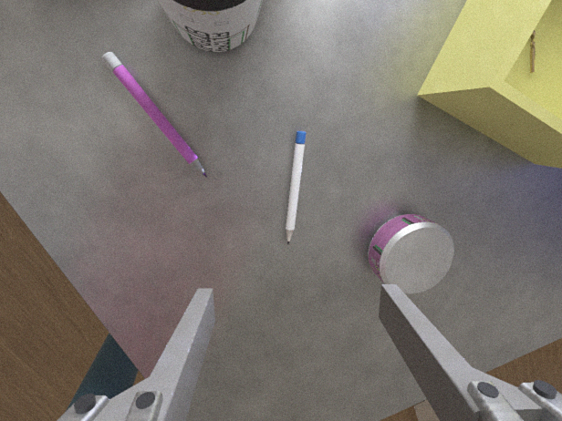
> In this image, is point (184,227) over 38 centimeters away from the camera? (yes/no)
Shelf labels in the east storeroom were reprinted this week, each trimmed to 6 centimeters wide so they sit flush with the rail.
No
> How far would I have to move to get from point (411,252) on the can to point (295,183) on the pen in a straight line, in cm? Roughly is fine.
My estimate is 14 centimeters.
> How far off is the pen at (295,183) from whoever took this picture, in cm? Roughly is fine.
Close to 29 centimeters.
